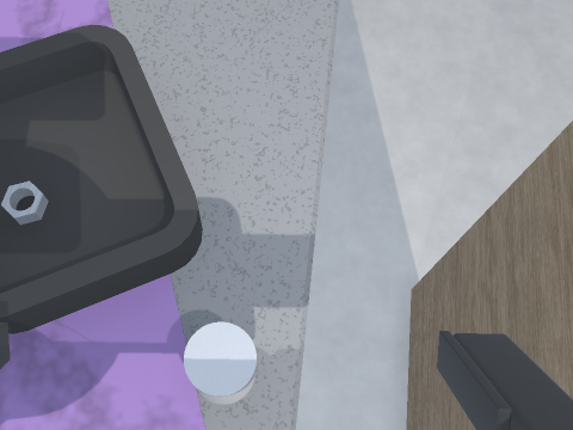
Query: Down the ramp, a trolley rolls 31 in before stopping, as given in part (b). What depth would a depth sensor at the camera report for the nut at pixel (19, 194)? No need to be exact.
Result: 8 in
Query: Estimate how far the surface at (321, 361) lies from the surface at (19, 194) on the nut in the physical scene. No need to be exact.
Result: 38 in
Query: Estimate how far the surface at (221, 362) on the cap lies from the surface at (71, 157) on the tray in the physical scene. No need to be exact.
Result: 4 in
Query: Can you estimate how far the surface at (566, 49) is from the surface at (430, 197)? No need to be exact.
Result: 21 in
